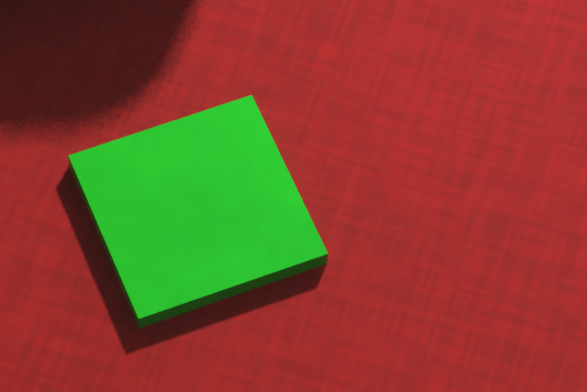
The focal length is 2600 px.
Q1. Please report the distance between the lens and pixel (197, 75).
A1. roughly 890 mm

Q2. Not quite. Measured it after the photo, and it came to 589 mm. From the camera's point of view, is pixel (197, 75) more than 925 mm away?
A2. no

